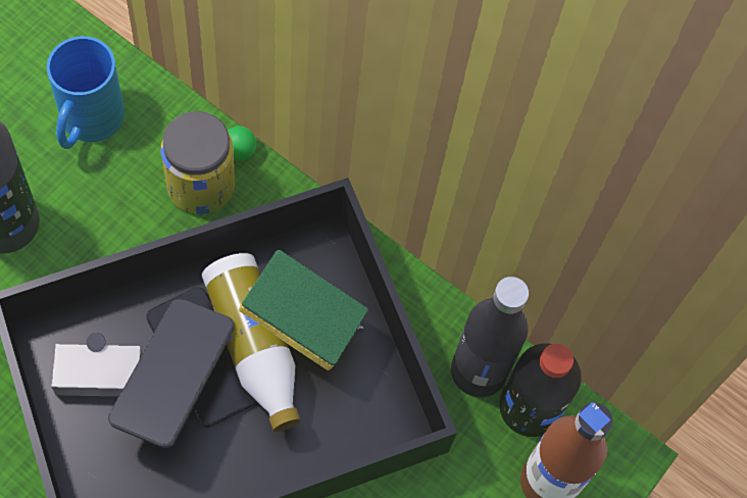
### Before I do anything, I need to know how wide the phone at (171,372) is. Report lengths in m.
approx. 0.07 meters

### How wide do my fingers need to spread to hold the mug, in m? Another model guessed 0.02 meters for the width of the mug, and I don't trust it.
approx. 0.07 meters

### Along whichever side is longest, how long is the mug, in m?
approx. 0.12 meters

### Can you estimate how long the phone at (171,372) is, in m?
approx. 0.15 meters

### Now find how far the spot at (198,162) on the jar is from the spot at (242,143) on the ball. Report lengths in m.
approx. 0.11 meters

